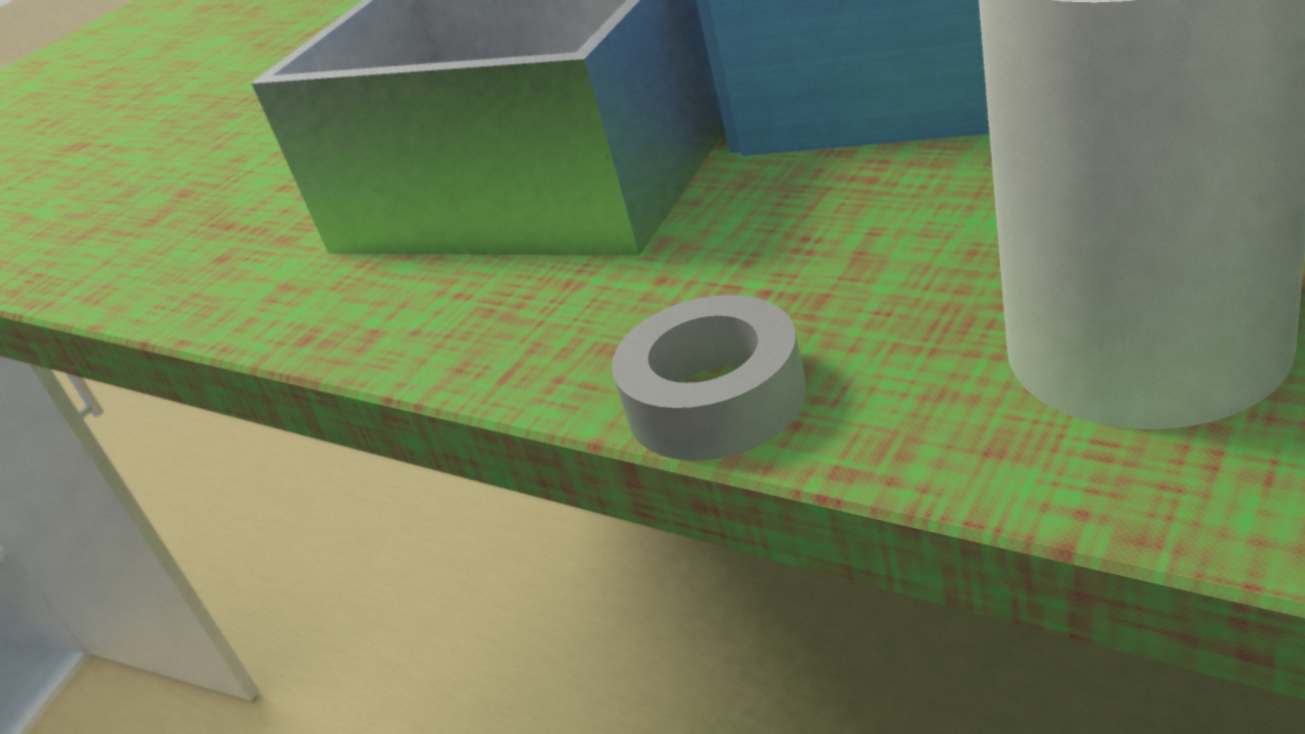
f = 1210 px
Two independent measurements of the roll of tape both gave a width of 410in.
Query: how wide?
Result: About 2in, going by the photo. Is 410in a typo?
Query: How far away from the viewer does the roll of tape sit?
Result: Roughly 12.7in.
